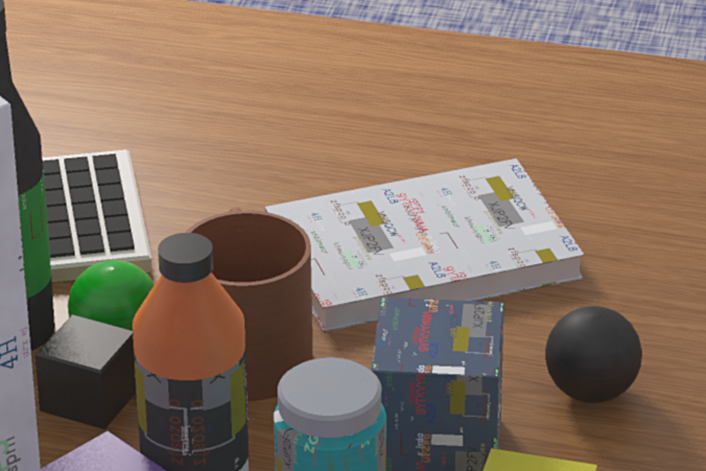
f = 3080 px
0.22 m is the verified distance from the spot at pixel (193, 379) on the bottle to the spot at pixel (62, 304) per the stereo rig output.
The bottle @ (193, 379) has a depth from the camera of 1.48 m.
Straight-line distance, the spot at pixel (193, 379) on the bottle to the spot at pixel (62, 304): 0.22 m.
